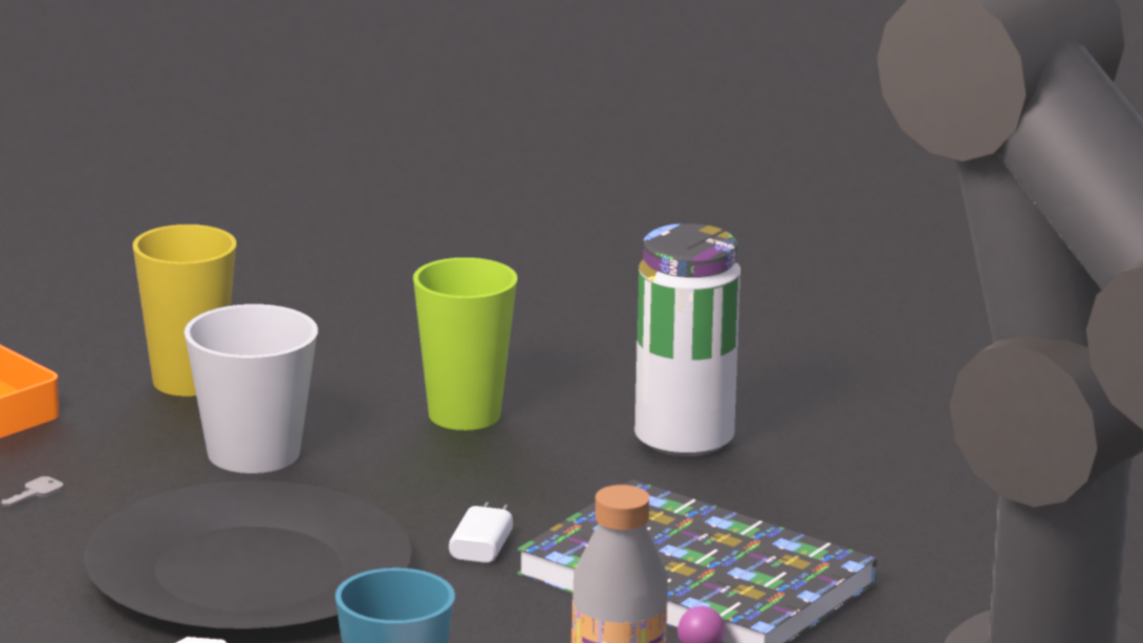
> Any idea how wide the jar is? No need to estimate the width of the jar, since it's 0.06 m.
0.06 m
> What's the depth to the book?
That's 2.2 m.
